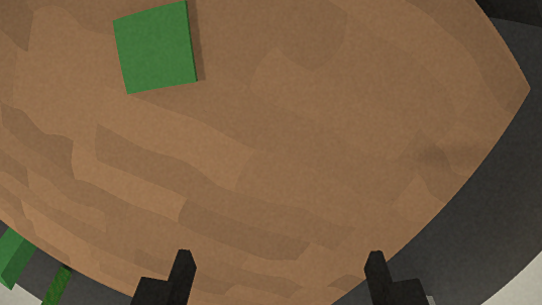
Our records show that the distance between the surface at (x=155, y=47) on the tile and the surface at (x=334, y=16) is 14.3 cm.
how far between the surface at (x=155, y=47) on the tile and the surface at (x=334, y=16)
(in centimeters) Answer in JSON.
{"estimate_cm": 14.3}
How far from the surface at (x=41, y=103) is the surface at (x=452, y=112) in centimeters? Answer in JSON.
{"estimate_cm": 44.5}
